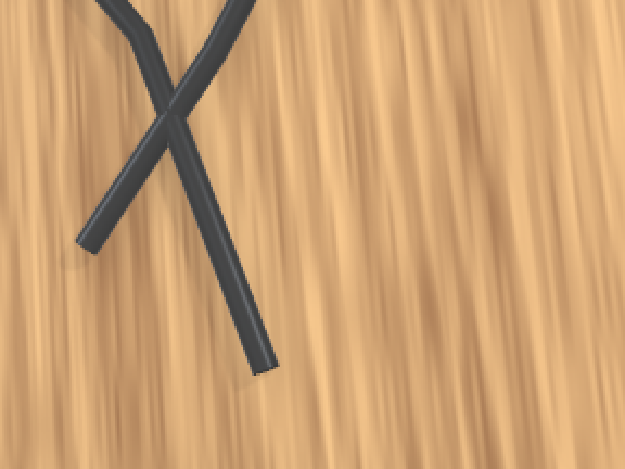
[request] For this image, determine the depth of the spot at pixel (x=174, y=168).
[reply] 165 millimetres
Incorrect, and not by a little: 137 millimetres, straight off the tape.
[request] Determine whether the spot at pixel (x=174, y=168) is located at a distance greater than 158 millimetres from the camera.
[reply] no
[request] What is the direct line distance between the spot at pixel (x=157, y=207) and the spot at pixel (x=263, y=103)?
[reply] 17 millimetres
